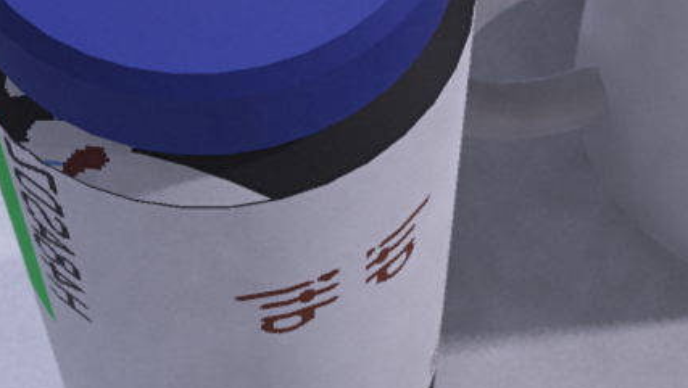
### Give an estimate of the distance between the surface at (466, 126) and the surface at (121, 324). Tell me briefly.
Looks like 102 mm.

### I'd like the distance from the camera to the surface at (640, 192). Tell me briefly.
345 mm or so.

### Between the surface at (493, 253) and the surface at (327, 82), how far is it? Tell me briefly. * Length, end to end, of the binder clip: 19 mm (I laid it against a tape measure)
It comes to 154 mm.

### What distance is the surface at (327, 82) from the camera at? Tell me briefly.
I'd estimate 202 mm.

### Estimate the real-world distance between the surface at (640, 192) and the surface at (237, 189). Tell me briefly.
About 147 mm, straight-line.

